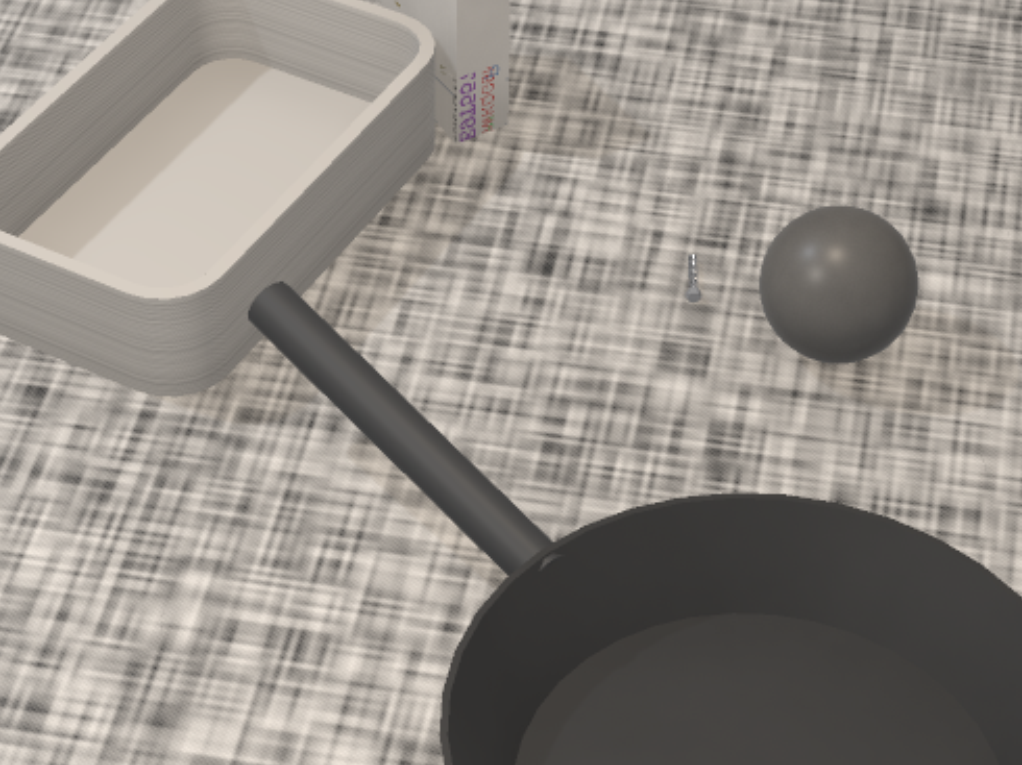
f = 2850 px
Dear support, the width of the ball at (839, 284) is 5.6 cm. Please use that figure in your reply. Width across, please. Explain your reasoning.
Actual span = 5.6 cm (as stated)
No estimate is needed, so the answer is 5.6 cm.
